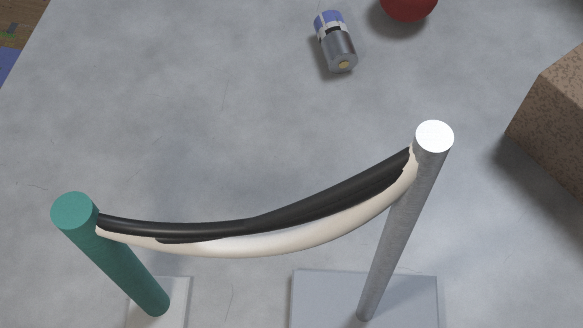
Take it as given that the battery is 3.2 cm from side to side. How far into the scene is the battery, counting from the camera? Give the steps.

Actual span = 3.2 cm (as stated)
Edge pixels: (320, 46), (349, 36)
Apparent span = √((349 - 320)² + (46 - 36)²) = 31 px
Focal length ≈ 570 px
Distance from the camera = focal length × actual span / apparent span = 570 × 3.2 / 31 = 58.8 cm
